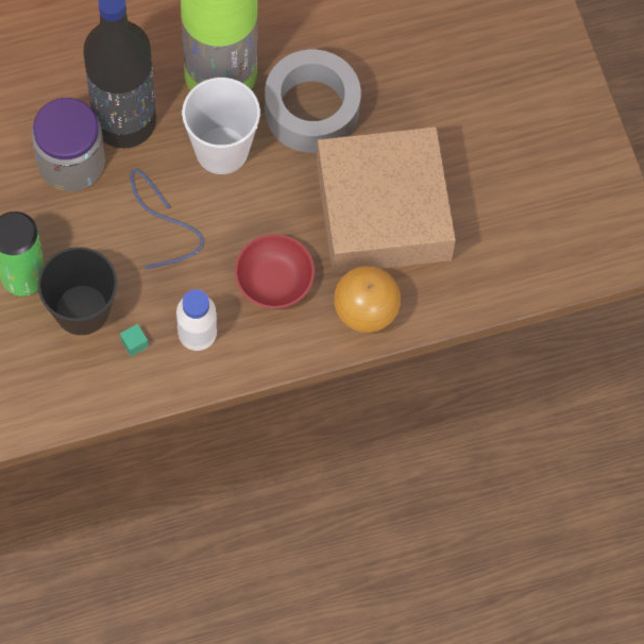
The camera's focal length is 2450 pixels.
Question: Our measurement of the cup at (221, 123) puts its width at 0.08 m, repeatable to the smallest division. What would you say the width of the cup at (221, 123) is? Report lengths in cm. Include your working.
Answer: Physical size = 8.0 cm, as given
Answer: 8.0 cm
